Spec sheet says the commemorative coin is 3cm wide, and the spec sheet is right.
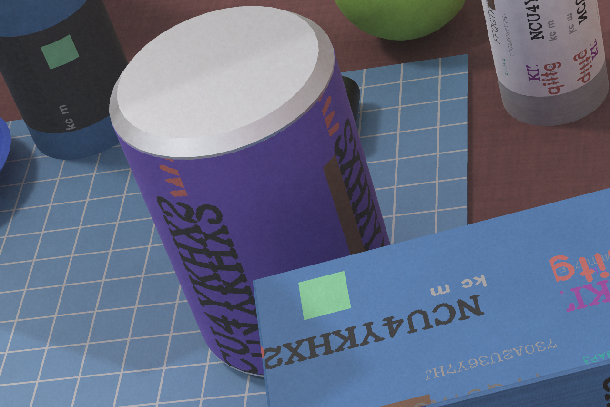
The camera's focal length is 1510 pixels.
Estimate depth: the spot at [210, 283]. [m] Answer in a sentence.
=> The distance from the camera to the spot at [210, 283] is 0.493 meters.
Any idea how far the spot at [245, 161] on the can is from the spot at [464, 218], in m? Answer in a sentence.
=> A straight line from the spot at [245, 161] on the can to the spot at [464, 218] would be 0.132 meters long.
